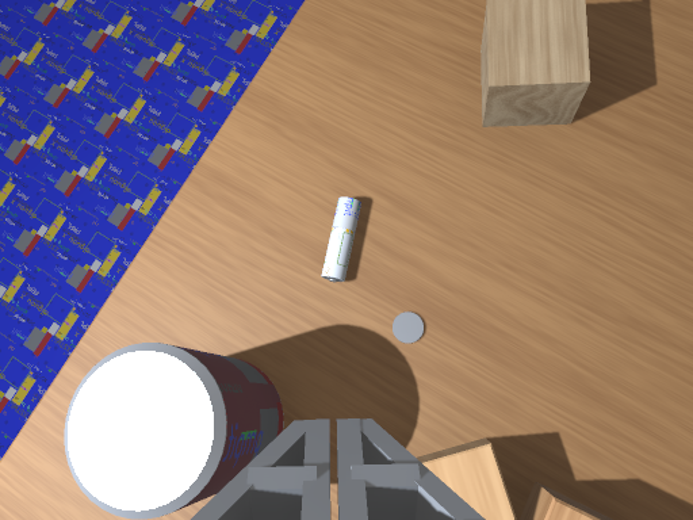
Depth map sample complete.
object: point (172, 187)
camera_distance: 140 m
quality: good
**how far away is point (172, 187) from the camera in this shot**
It looks closer to 141.2 cm, so I'd double-check that 140 m.

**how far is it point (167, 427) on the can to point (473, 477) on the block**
14.6 cm

